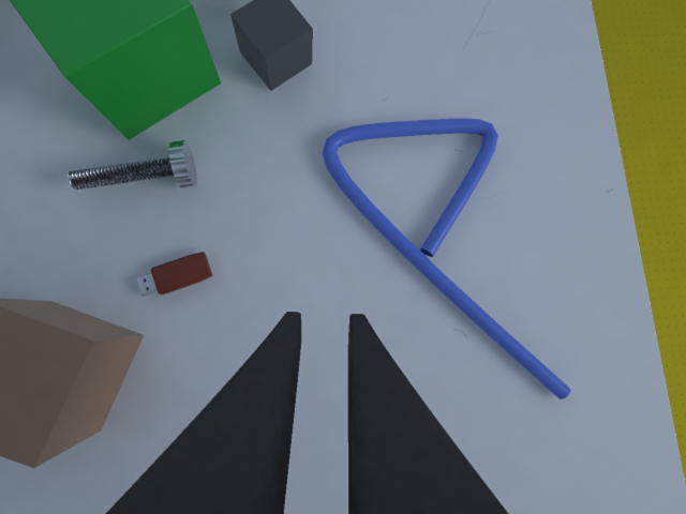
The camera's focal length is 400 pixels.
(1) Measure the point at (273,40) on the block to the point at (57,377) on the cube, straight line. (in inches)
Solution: 5.7
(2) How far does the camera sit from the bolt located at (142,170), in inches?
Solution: 6.4
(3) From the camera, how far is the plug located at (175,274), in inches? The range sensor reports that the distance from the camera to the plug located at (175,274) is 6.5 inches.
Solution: 6.5
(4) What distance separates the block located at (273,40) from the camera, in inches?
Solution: 6.4
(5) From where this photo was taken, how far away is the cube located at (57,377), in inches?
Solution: 4.9
